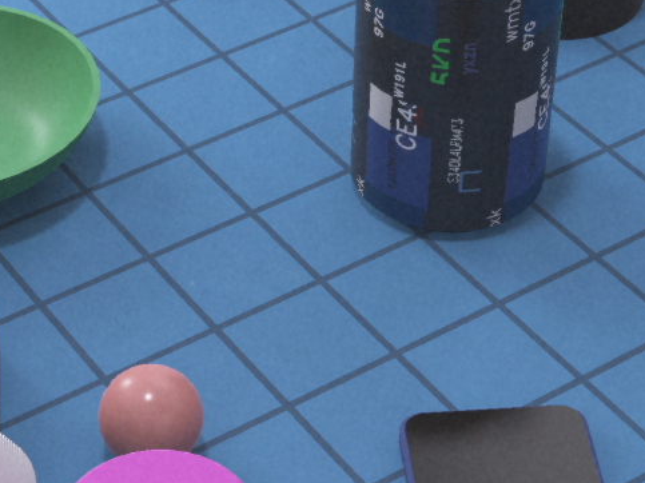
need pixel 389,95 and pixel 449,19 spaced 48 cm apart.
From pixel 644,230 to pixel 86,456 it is 25.9 cm.
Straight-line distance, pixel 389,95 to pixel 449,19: 5 cm.
